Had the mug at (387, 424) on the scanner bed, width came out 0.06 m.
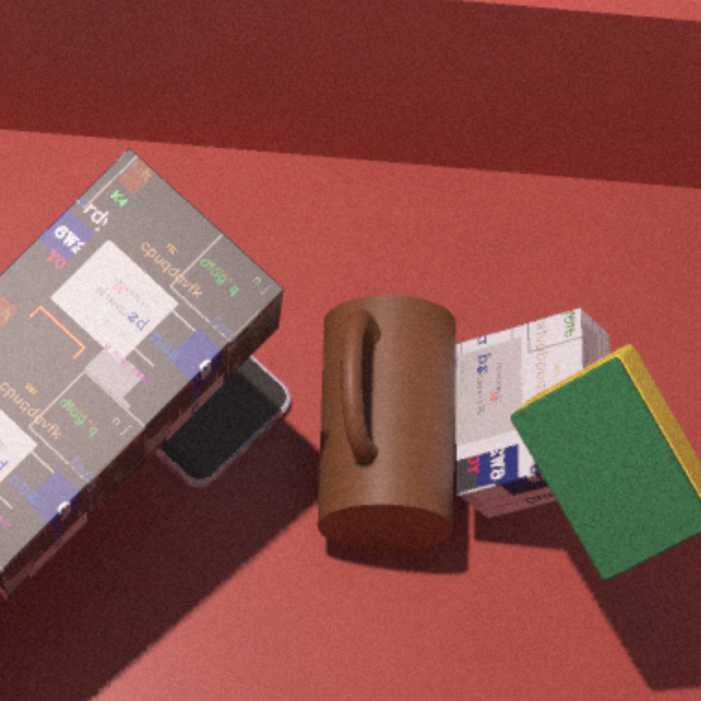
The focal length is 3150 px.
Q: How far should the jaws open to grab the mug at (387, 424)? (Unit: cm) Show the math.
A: Physical span ≈ 6.0 cm (given)
So the width is 6.0 cm.
